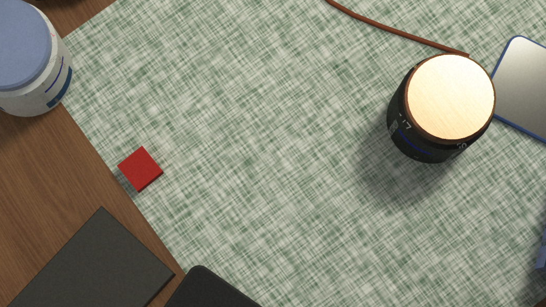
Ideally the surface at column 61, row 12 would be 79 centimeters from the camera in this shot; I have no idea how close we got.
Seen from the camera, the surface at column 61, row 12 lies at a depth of 100.7 centimeters.
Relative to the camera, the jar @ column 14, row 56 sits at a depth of 88.8 centimeters.
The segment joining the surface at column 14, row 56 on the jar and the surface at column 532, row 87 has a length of 42.5 centimeters.
